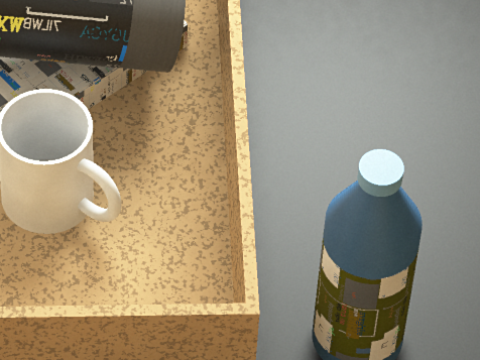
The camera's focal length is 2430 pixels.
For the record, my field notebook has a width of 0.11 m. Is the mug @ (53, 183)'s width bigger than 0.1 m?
nope

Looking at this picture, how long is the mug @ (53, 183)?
0.11 m

